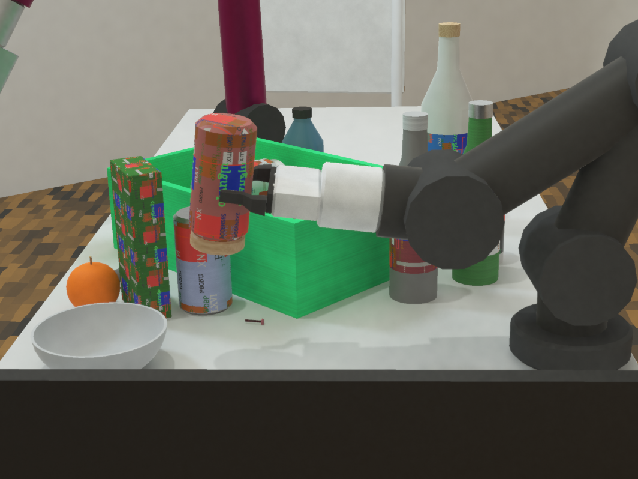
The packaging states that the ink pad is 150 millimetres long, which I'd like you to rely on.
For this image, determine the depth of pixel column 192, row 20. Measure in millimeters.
approximately 4157 millimetres
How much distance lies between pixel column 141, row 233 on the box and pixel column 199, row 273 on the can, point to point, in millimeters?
approximately 86 millimetres
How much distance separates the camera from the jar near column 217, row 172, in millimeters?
approximately 1016 millimetres
